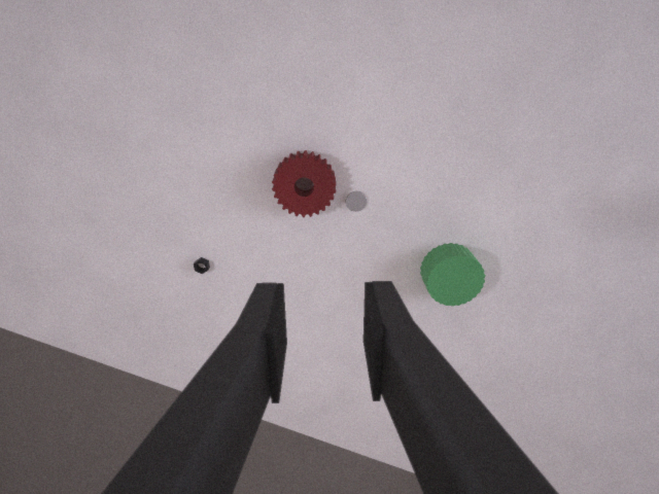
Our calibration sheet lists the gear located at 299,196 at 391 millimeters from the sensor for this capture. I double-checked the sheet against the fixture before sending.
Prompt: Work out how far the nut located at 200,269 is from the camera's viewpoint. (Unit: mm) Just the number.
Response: 443

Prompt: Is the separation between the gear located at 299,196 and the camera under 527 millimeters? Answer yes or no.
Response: yes

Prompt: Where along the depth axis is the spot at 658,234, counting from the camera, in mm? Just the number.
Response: 442

